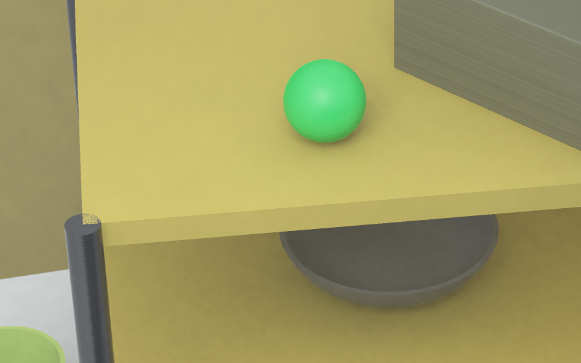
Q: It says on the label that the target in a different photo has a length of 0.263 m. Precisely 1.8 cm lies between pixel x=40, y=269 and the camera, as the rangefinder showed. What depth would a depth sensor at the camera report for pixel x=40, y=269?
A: That 1.8 cm doesn't fit this picture. I'd estimate 1.789 m.
